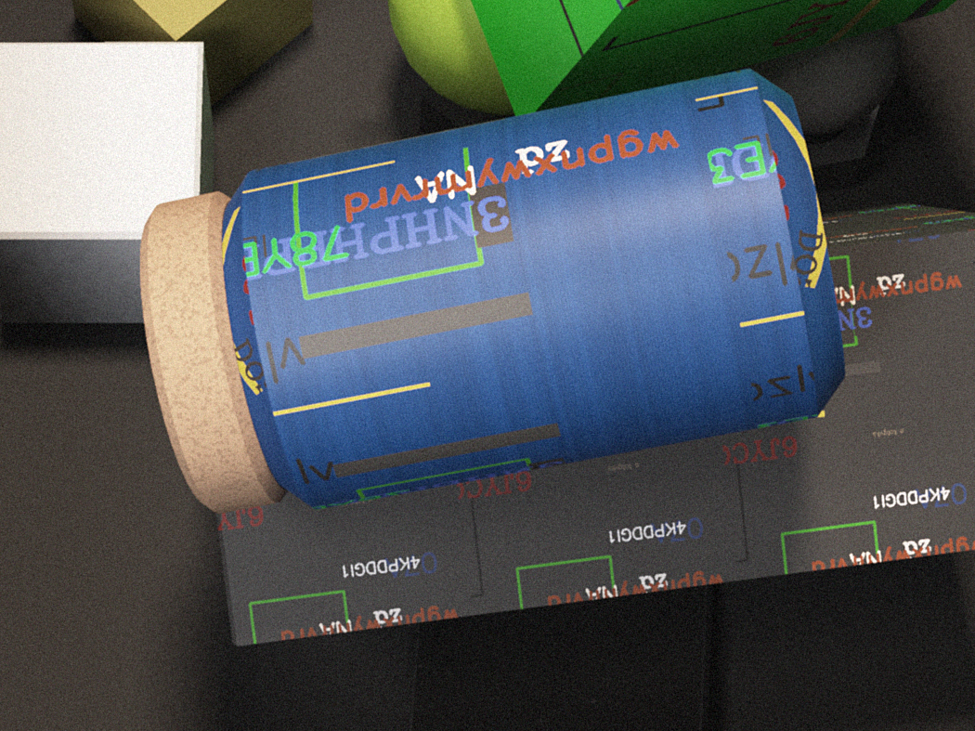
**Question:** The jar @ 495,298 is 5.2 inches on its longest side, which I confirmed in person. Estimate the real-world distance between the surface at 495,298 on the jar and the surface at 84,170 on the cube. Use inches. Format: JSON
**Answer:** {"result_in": 7.9}

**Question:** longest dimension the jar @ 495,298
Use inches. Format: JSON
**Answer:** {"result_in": 5.2}

